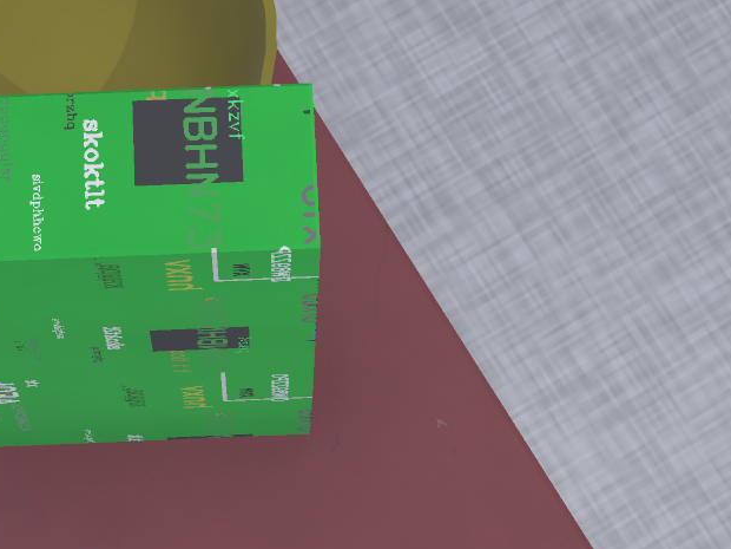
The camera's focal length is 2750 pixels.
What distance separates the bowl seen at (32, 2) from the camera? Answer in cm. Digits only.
79.9

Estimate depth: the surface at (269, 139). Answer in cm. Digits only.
60.3

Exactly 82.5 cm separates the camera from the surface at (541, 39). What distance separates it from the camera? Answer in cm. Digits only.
82.5

